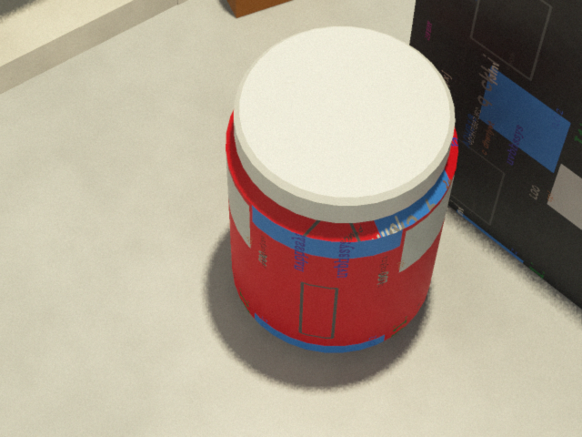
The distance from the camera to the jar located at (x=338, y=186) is 42.1 cm.
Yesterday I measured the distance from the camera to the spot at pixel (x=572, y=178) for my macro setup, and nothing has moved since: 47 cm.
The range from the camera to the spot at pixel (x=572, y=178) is 47 cm.
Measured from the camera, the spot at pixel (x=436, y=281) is 53.1 cm away.
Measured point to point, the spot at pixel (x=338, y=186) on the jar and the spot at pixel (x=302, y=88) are 4.2 cm apart.
